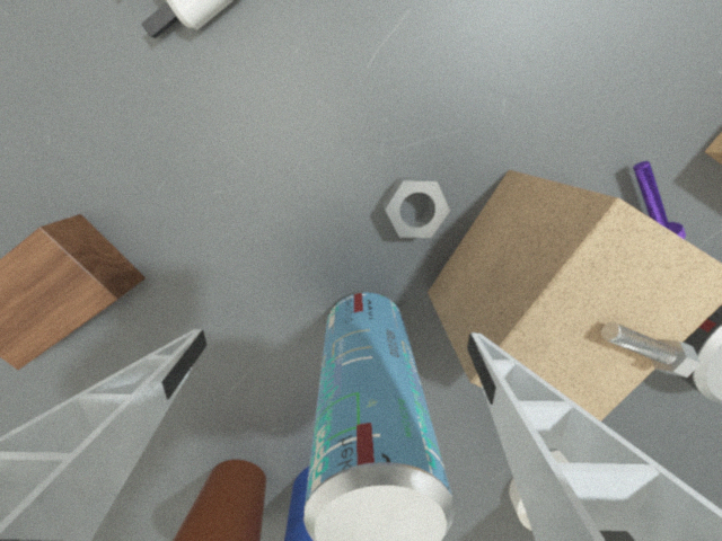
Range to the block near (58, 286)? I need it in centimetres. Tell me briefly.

Roughly 19 cm.

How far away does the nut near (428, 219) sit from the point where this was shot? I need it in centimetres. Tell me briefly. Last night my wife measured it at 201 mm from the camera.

Based on your figure, 20.1 cm.

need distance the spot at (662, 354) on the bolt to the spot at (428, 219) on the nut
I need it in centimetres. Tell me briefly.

12.1 cm

